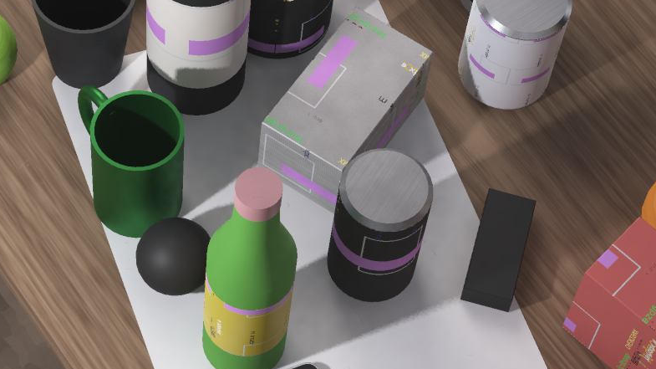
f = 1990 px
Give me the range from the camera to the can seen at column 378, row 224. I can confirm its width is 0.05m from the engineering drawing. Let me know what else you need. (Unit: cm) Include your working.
Real size = 5.0 cm, as given
Endpoints: (335, 214), (423, 236)
Size in the image = √((423 − 335)² + (236 − 214)²) = 91 px
Distance = focal length × real size / size in the image = 1990 × 5.0 / 91 = 109.3 cm
